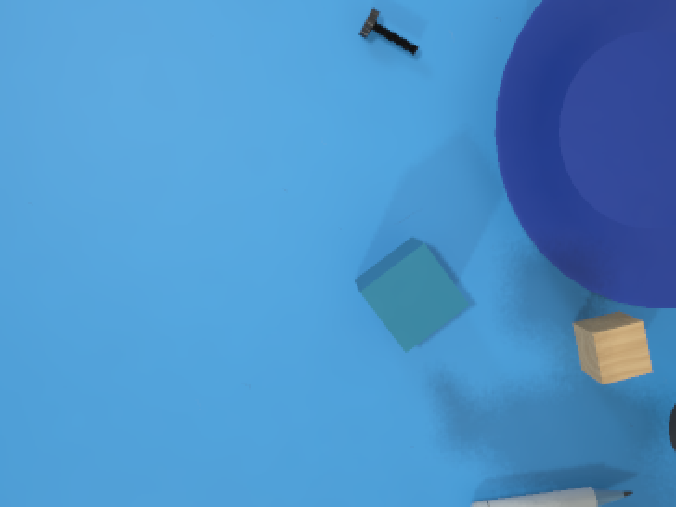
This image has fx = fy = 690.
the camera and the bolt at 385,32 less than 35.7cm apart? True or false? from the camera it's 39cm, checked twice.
false
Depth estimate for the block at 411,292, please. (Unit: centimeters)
37.4cm
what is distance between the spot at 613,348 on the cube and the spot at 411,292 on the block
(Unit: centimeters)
12.8cm
